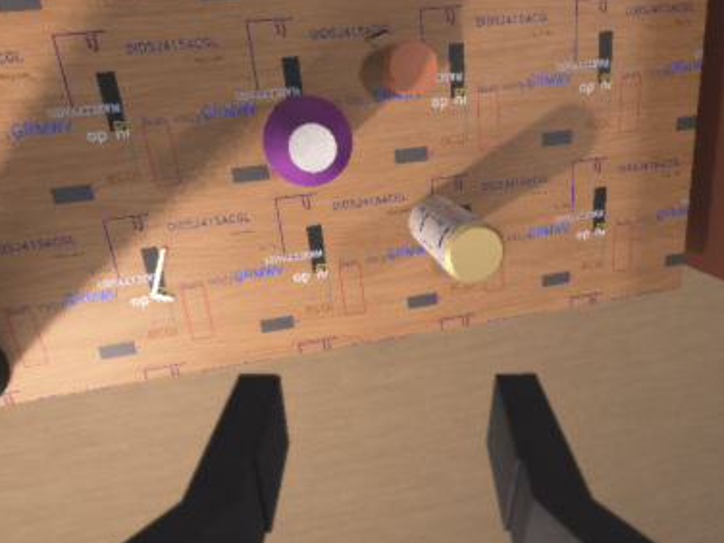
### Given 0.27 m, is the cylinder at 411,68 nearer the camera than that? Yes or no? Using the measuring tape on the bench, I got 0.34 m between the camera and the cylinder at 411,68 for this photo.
no

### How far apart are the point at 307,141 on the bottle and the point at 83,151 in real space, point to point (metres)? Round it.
0.19

